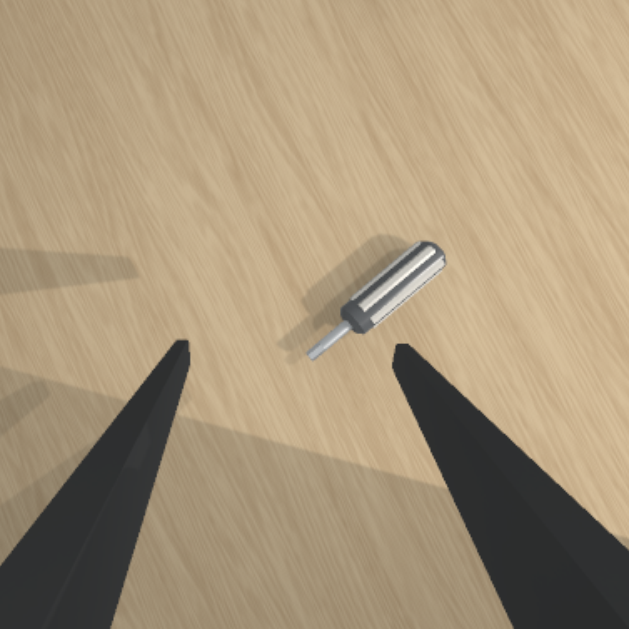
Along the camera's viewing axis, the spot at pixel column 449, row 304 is 23.1 cm out.
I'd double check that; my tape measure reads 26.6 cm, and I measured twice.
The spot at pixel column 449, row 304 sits 26.6 cm from the camera.
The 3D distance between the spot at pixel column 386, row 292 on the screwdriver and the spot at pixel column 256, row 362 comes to 10.2 cm.
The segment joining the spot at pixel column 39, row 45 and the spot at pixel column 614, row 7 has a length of 43.6 cm.
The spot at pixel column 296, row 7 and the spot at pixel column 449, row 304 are 25.2 cm apart.
